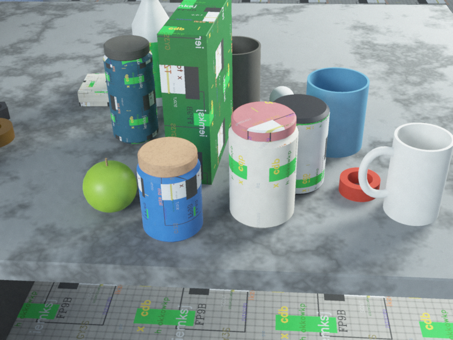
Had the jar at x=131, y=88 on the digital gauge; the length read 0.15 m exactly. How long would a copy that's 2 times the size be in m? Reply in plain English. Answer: That comes to 0.3 m.
